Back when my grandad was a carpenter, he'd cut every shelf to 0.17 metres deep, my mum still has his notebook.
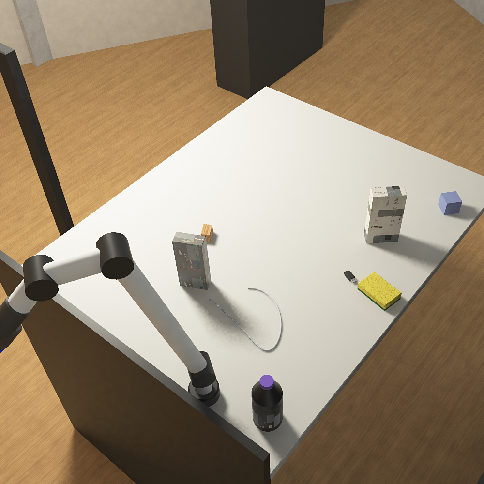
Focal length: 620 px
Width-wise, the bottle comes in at 0.07 metres.
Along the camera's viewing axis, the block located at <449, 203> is 1.84 metres out.
